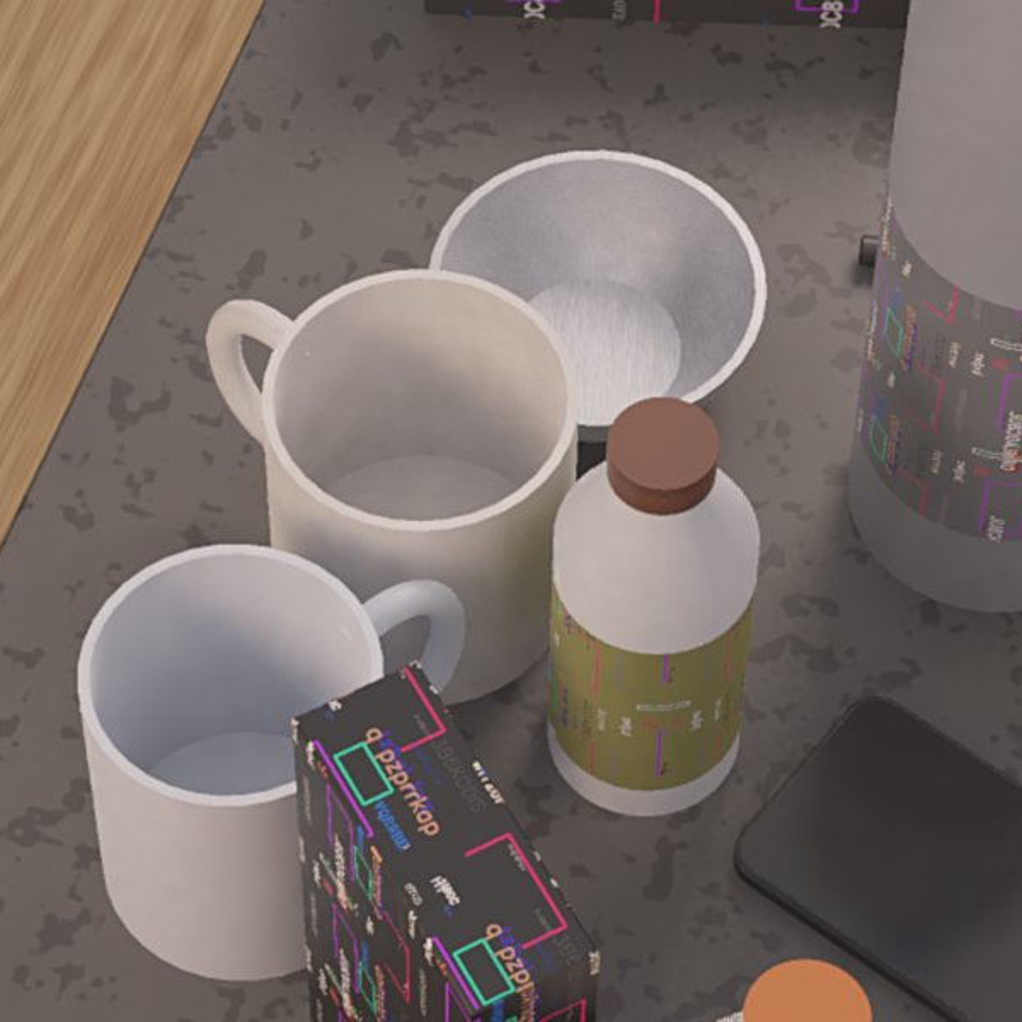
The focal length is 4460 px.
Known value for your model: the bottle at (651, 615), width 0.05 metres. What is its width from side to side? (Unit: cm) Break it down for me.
Actual size ≈ 5.0 cm (given)
No estimate is needed, so the answer is 5.0 cm.
